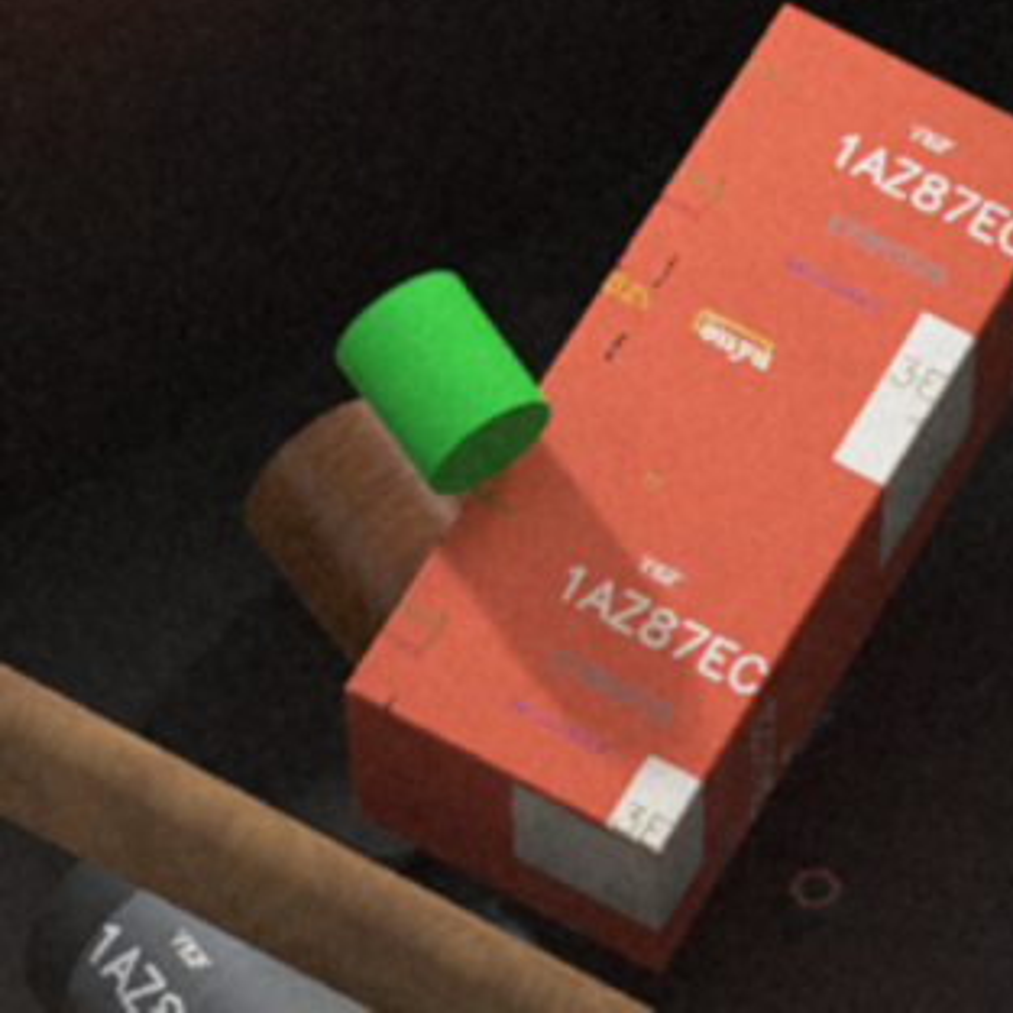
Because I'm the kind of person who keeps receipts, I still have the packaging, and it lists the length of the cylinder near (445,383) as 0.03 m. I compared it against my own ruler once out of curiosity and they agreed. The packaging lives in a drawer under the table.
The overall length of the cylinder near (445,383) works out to 0.03 m.
